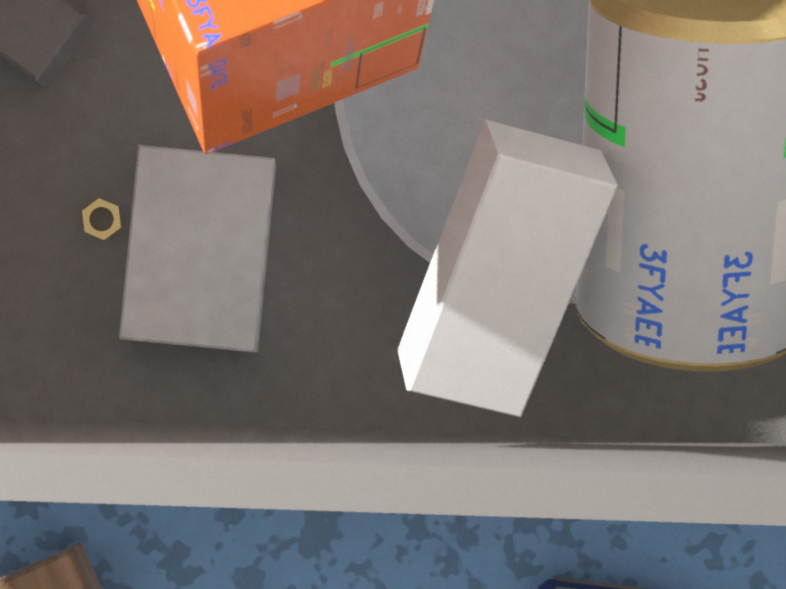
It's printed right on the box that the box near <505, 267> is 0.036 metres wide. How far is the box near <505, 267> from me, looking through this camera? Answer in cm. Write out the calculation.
True size ≈ 3.6 cm (given)
Opposite edges: (438, 245), (570, 295)
Apparent size = √((570 − 438)² + (295 − 245)²) = 141 px
Focal length ≈ 2060 px
Depth = focal length × true size / apparent size = 2060 × 3.6 / 141 = 52.6 cm
